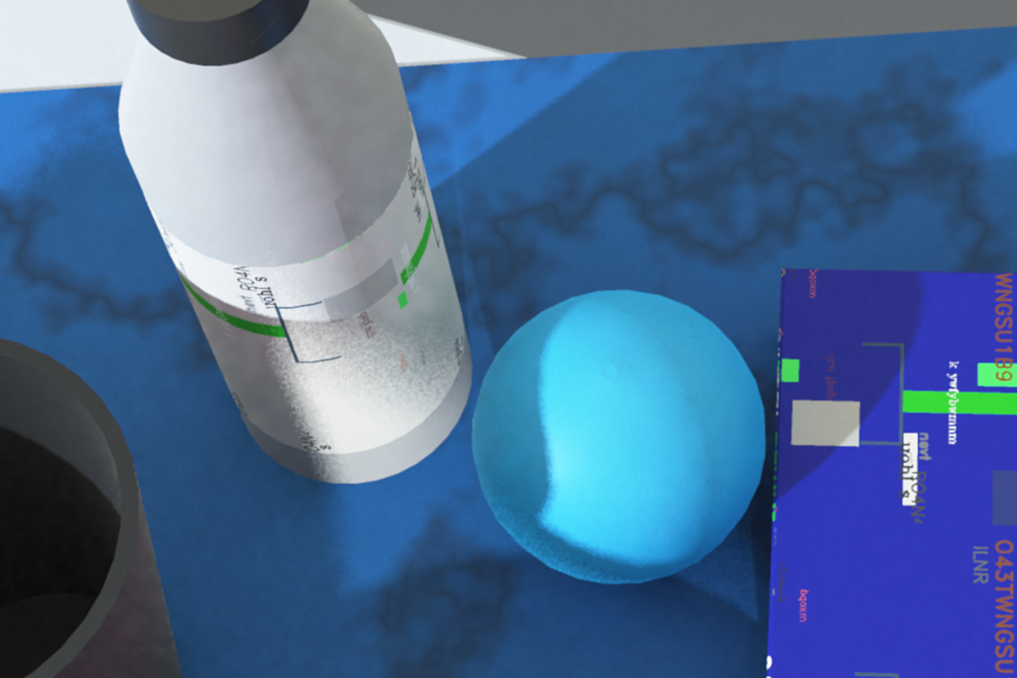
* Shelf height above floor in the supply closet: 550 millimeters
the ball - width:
56 millimeters
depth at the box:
546 millimeters
